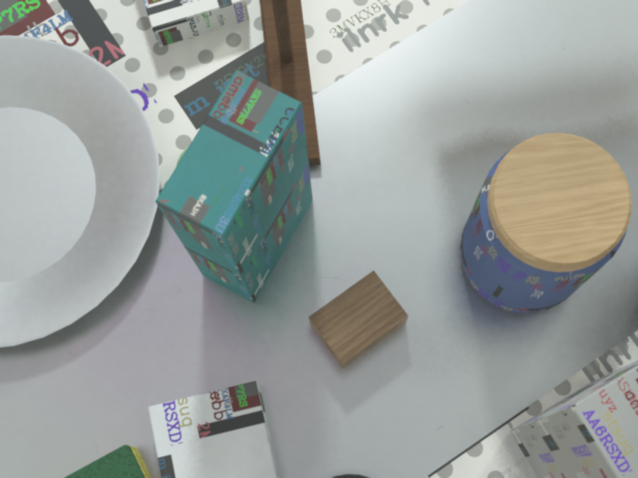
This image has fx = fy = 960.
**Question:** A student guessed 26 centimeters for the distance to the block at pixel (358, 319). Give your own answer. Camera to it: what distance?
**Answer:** around 61.8 centimeters

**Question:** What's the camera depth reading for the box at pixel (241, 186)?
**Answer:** around 49.3 centimeters

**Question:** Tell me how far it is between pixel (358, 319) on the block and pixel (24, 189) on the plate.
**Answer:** around 25.2 centimeters

